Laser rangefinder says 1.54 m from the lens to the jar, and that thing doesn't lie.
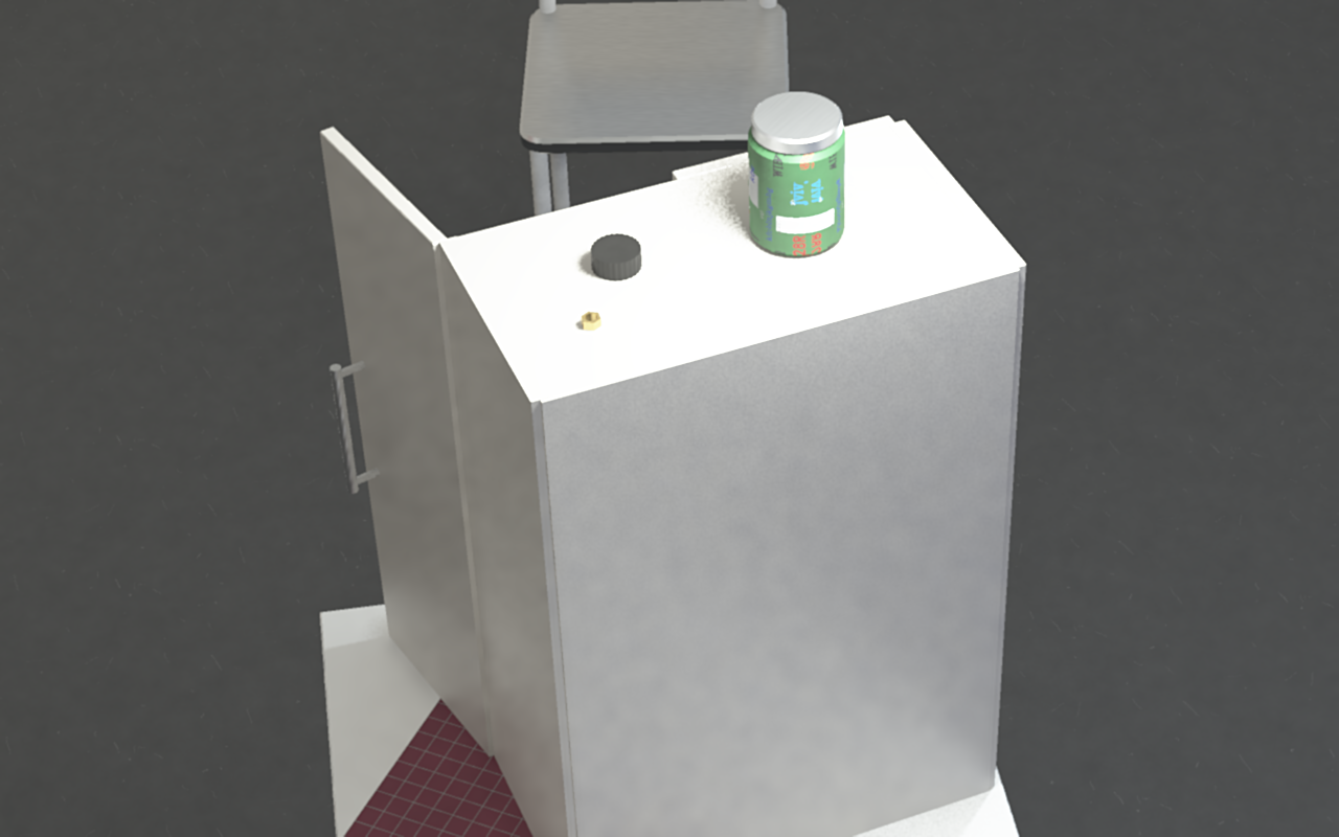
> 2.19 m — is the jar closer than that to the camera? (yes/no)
Yes.
